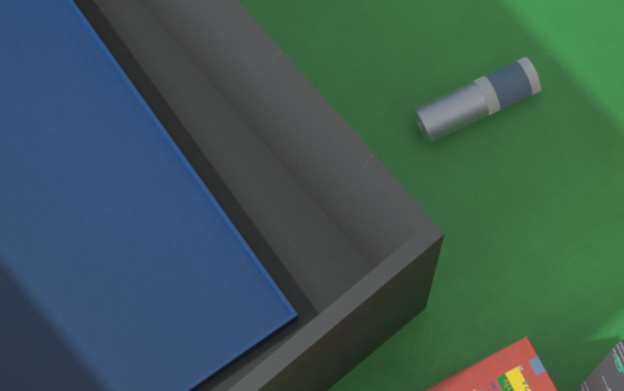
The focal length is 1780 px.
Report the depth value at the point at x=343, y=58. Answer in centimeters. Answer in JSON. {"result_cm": 100.4}
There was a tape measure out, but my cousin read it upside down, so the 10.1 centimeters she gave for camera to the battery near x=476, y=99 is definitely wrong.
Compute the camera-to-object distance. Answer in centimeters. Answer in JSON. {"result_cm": 97.5}
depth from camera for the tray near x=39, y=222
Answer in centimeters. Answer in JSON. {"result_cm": 97.5}
